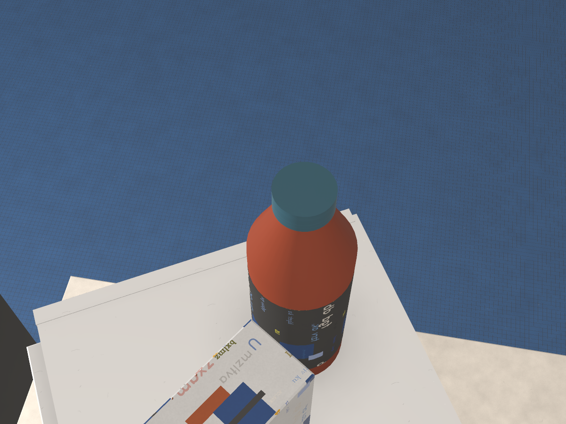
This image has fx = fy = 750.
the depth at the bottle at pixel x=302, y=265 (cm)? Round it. 36
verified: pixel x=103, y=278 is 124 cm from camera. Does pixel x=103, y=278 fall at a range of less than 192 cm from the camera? Yes.
